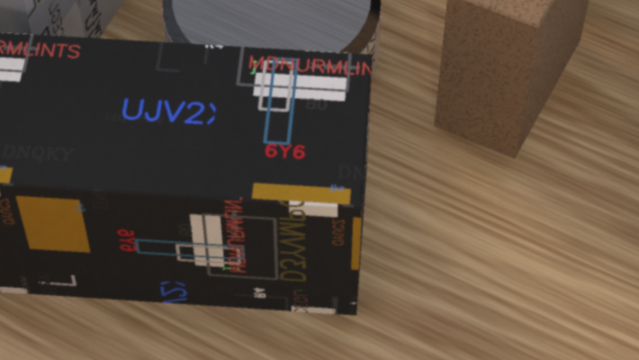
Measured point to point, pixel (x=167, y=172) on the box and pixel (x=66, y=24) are 12 cm apart.
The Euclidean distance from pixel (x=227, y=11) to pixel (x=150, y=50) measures 6 cm.
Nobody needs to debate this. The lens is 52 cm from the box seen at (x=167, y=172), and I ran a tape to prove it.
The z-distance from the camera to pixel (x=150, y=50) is 55 cm.
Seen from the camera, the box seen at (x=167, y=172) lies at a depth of 52 cm.
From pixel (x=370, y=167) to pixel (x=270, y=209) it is 10 cm.
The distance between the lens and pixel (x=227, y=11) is 61 cm.
